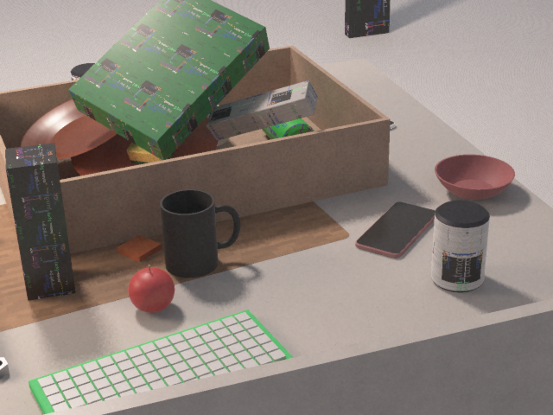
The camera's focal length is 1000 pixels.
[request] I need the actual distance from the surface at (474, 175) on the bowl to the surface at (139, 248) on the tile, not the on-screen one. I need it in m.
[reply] 0.58 m
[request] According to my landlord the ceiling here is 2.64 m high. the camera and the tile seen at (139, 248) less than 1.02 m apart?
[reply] no
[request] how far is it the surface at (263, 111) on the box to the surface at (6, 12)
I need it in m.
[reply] 3.51 m
